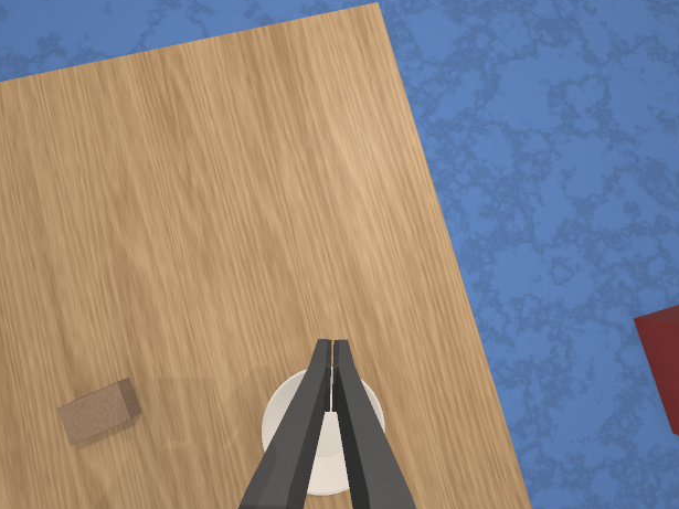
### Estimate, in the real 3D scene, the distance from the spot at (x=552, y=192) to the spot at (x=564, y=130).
27.1 cm

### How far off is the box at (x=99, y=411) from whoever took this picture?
35.2 cm

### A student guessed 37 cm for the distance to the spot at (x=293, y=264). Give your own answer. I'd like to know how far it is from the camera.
40.5 cm

